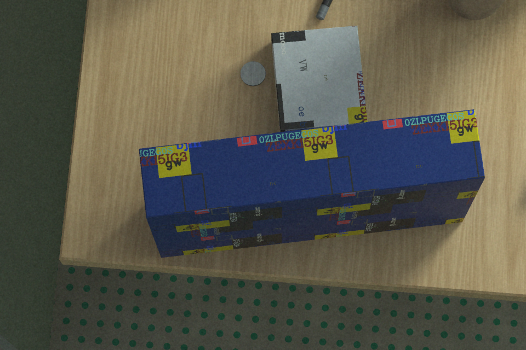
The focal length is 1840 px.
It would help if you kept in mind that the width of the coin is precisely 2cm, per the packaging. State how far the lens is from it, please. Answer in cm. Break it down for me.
Real size = 2.0 cm (as stated)
Opposite edges: (240, 73), (265, 73)
Size in the image = 265 - 240 = 25 px
Distance from the camera = focal length * real size / size in the image = 1840 * 2.0 / 25 = 147.2 cm
